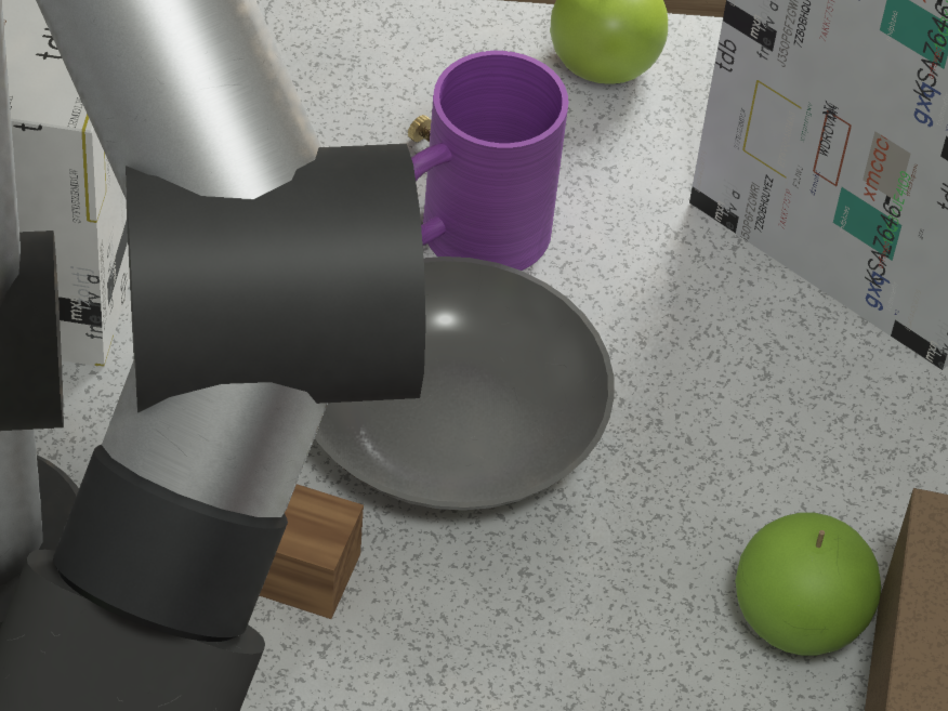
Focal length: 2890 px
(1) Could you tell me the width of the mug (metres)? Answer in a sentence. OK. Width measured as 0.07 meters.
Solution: In reality, the mug is 0.07 meters wide.
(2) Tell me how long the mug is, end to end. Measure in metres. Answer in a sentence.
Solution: The longest visible dimension of the mug is 0.11 meters.
